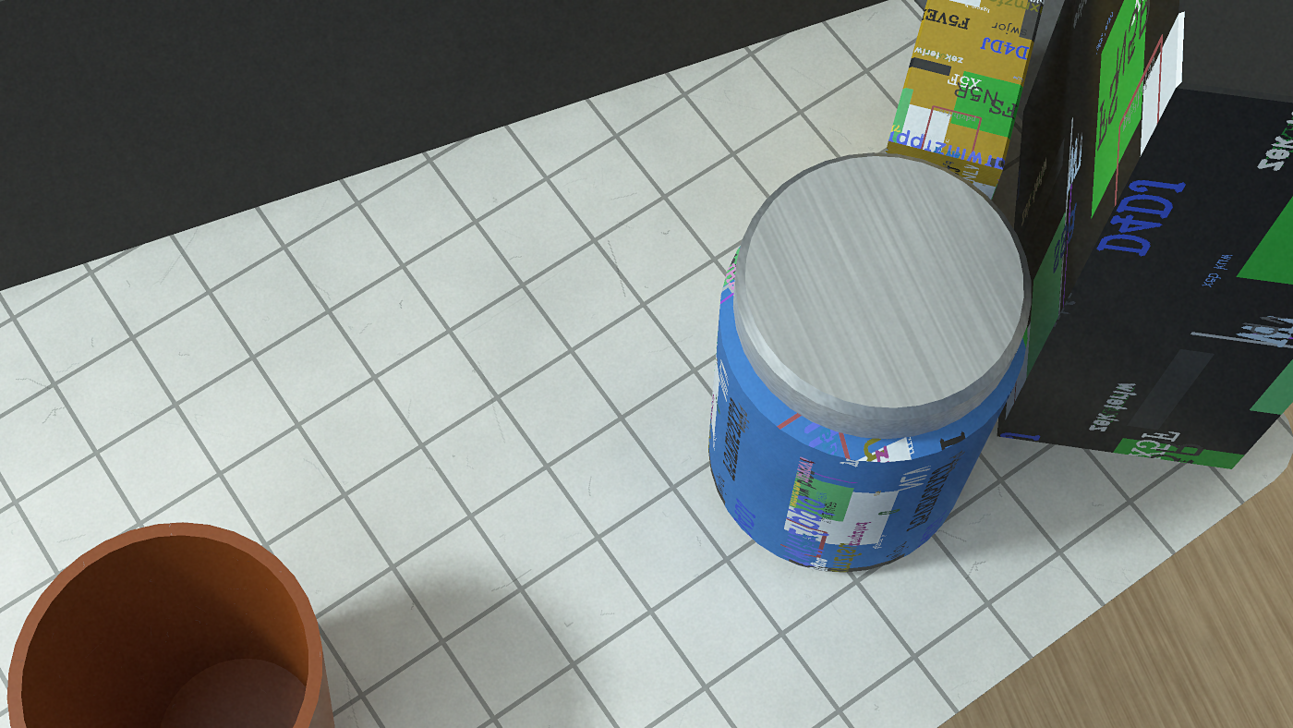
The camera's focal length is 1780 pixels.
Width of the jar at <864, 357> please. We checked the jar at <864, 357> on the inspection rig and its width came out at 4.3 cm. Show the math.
Actual size = 4.3 cm (given)
No estimate is needed, so the answer is 4.3 cm.
